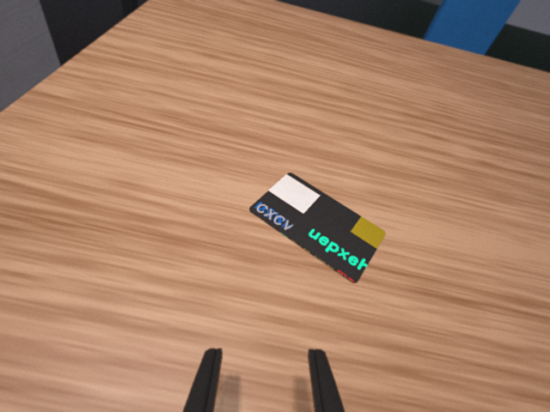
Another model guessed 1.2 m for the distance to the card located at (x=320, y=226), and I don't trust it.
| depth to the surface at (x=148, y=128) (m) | 0.254 |
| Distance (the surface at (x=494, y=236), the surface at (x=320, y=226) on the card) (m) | 0.143 |
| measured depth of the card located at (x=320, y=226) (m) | 0.22 |
